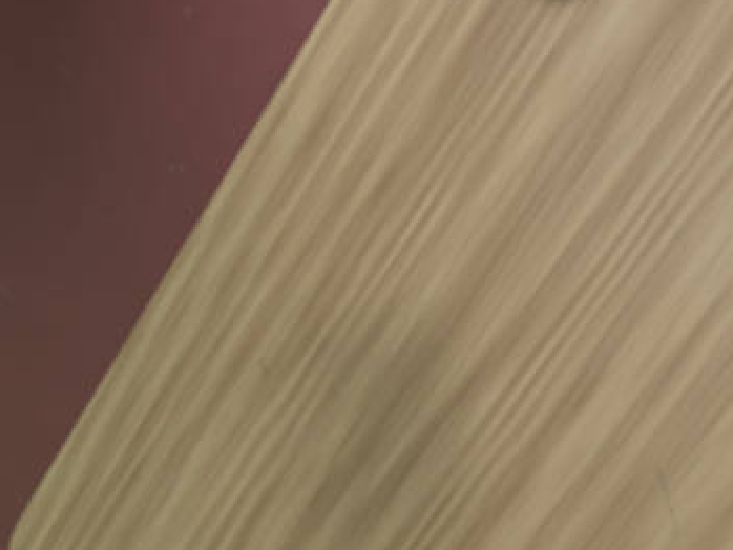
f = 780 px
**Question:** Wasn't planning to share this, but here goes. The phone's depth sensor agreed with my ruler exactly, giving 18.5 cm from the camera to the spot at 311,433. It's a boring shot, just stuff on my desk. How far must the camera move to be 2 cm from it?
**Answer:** 16.5 cm

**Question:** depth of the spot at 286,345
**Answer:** 18.7 cm

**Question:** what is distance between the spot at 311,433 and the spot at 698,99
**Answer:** 11.4 cm

